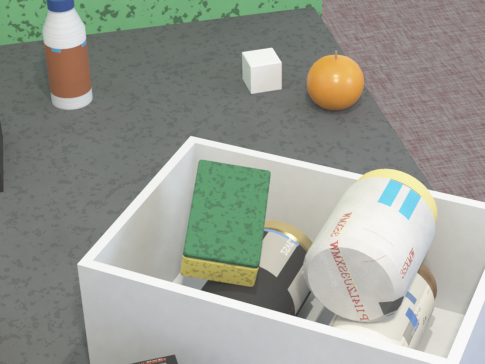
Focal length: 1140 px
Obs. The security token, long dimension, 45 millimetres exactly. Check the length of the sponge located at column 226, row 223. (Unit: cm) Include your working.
Distance from the camera ≈ 92.2 cm
Edges: (217, 281), (236, 165)
Apparent span = √((236 − 217)² + (281 − 165)²) = 118 px
True span = distance from the camera × apparent span ÷ focal length = 92.2 × 118 ÷ 1140 = 9.5 cm
